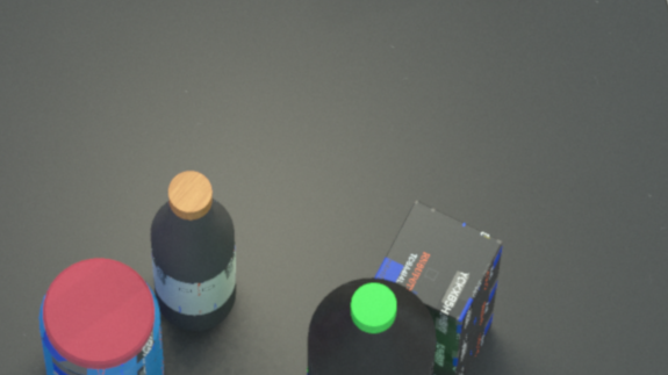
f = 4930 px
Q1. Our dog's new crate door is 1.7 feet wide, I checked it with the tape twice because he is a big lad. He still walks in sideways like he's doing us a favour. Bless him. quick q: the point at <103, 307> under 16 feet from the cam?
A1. yes

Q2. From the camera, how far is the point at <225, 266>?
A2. Roughly 12 feet.

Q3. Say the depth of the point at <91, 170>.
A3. Around 12 feet.

